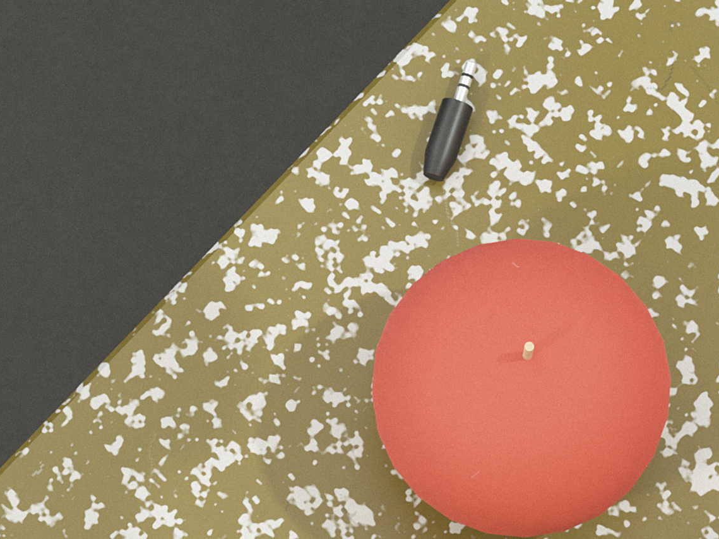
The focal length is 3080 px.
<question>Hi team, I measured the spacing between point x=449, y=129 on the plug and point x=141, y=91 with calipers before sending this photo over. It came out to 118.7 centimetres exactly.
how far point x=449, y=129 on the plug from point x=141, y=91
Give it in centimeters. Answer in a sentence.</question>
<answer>Between point x=449, y=129 on the plug and point x=141, y=91, the distance is 118.7 centimetres.</answer>
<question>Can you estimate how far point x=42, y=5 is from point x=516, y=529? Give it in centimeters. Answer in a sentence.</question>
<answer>The straight-line distance between point x=516, y=529 and point x=42, y=5 is 132.7 centimetres.</answer>
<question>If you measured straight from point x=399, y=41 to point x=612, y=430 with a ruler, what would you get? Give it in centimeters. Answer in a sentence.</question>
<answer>The direct distance between point x=399, y=41 and point x=612, y=430 works out to 129.6 centimetres.</answer>
